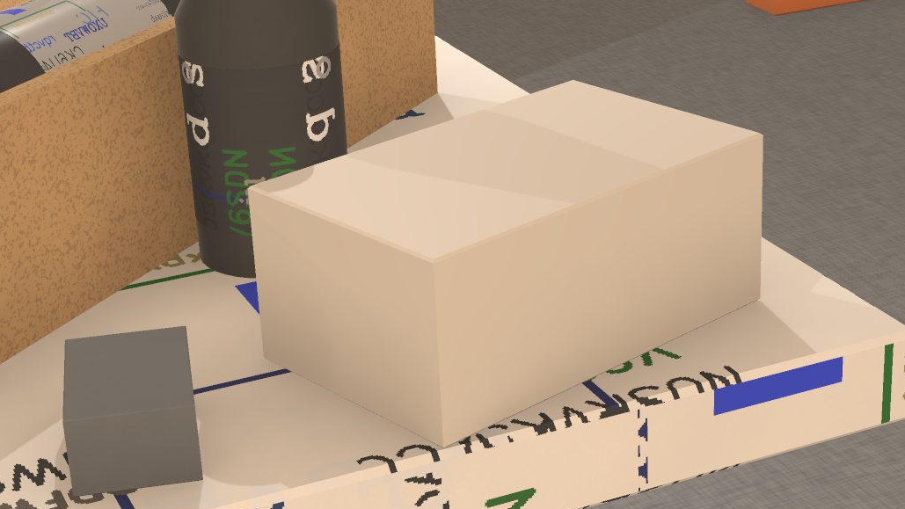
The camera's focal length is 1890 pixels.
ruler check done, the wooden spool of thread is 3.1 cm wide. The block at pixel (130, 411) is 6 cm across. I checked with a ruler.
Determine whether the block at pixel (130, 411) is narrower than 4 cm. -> No.
